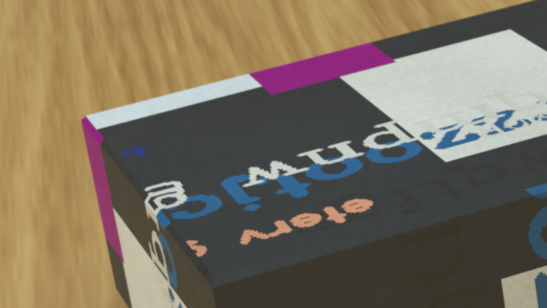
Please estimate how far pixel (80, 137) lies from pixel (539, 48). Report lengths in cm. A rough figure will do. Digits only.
12
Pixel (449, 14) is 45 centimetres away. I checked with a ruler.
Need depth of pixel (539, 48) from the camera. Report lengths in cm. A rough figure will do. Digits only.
33
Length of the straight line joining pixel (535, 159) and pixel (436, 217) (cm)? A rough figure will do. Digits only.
2
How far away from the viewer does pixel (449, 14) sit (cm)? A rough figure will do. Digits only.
45
